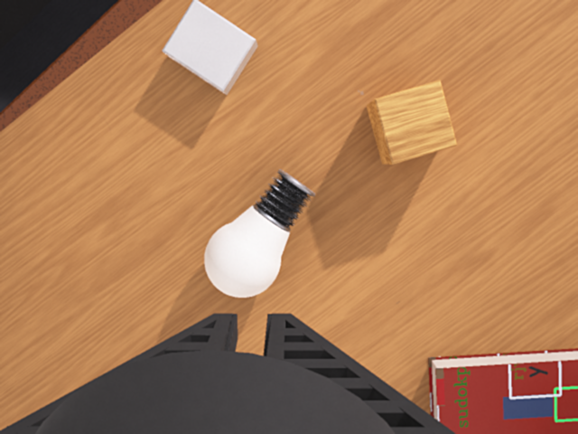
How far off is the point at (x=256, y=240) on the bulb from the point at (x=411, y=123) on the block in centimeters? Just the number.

10.3

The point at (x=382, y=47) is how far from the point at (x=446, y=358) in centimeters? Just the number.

19

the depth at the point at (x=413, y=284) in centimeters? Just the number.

33.7

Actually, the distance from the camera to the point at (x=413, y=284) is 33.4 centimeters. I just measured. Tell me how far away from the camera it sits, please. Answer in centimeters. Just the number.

33.4

